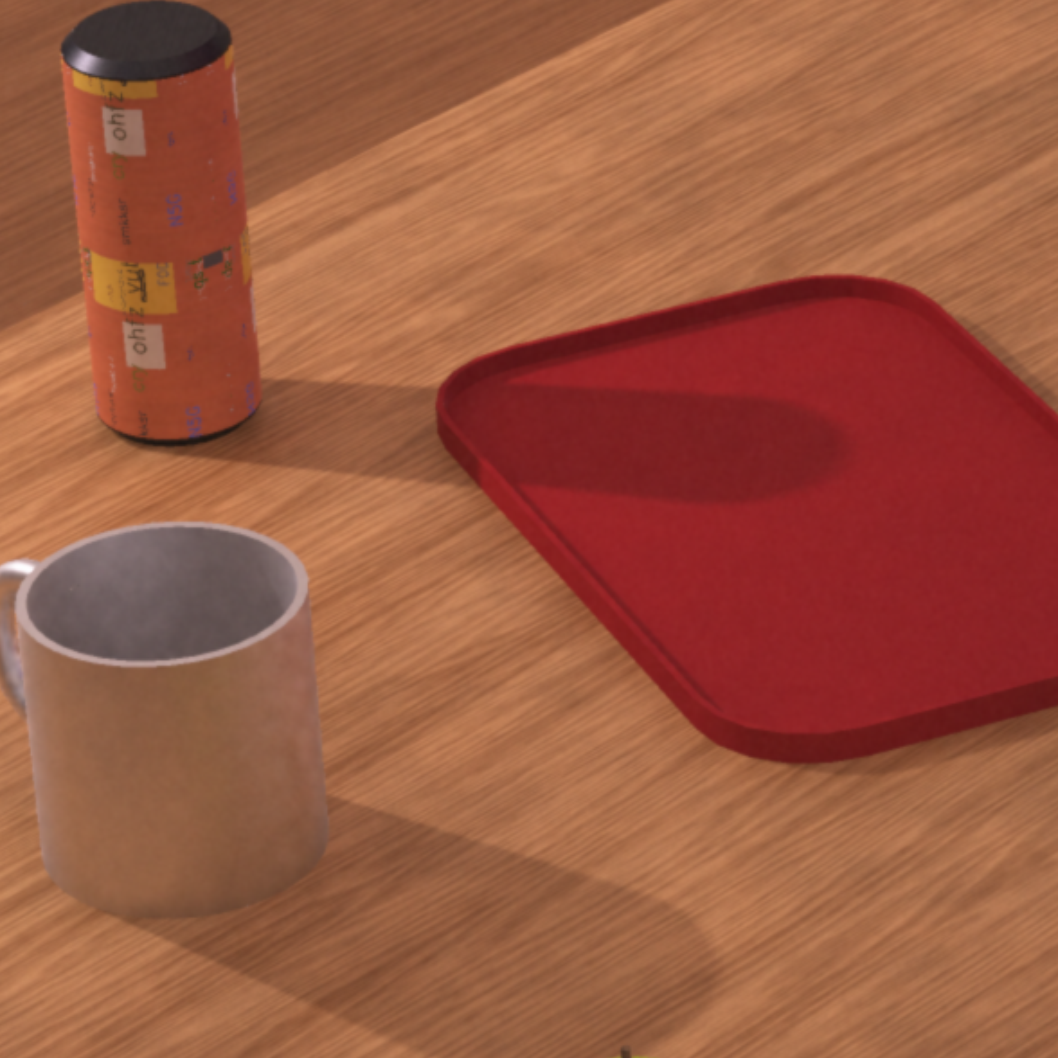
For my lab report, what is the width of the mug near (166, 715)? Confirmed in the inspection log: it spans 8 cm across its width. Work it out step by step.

True size: about 8.0 cm, as given
There's nothing to calculate: the width is 8.0 cm.
